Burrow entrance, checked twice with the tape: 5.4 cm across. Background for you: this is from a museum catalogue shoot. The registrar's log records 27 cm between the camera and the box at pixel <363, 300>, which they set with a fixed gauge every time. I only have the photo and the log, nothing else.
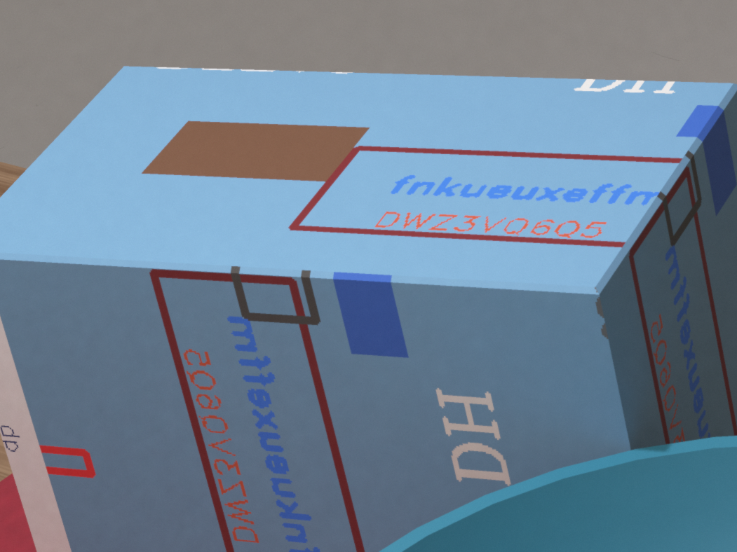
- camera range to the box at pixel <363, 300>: 27 cm
